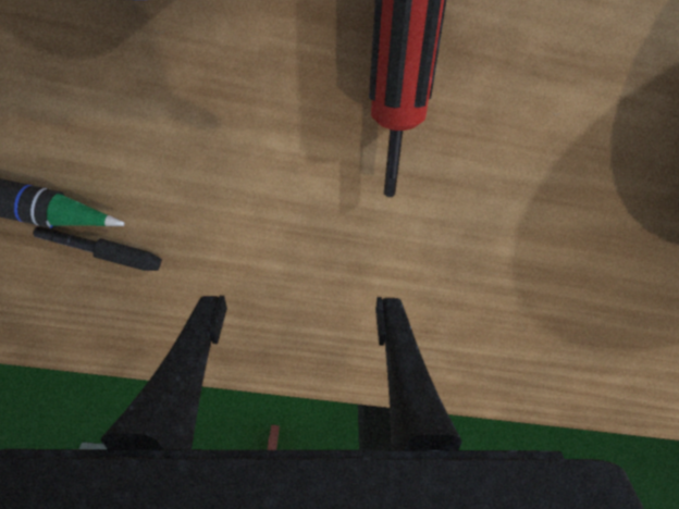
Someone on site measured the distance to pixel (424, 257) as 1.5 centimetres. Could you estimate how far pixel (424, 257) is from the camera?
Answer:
I think there's been a mix-up: it looks like 22.8 centimetres, not 1.5 centimetres.
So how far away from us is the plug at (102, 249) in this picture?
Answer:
21.3 centimetres.
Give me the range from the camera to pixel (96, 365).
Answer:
29 centimetres.
